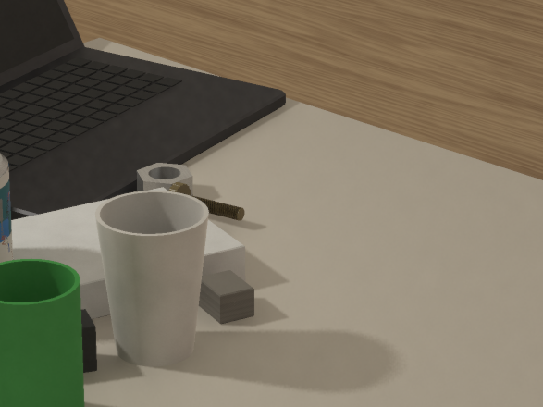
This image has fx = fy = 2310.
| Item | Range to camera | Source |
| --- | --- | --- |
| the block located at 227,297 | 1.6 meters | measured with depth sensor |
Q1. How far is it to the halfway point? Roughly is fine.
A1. 0.8 meters

